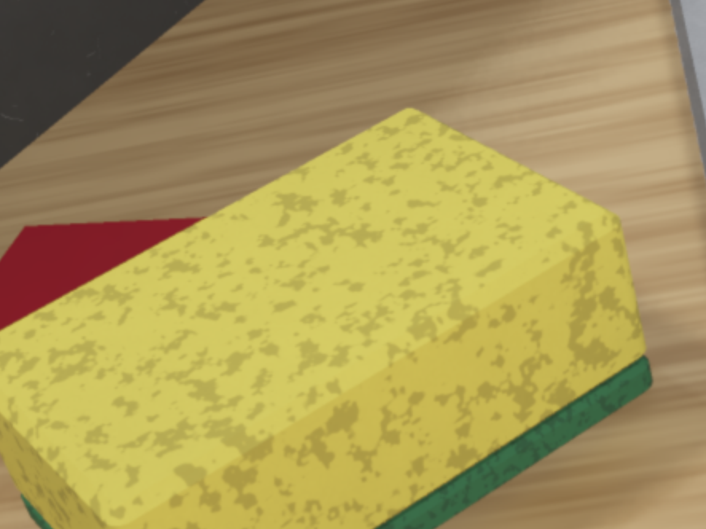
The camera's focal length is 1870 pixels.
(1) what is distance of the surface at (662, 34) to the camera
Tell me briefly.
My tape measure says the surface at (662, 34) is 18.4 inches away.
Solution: The answer is 18.4 inches.
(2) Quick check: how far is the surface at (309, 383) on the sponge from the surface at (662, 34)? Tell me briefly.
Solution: It comes to 7.6 inches.
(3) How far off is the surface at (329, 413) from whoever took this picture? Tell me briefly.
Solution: 12.3 inches from the camera.
